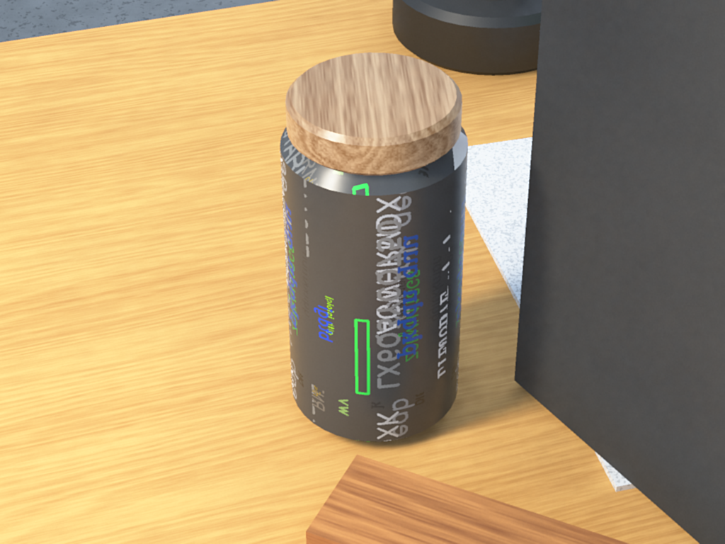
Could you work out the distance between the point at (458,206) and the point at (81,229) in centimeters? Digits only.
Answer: 23.5
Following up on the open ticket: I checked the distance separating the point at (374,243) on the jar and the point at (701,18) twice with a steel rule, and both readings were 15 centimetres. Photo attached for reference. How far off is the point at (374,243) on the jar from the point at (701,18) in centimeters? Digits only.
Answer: 15
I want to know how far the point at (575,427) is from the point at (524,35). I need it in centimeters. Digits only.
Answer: 30.4
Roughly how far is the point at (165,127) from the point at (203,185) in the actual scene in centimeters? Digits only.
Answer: 6.4
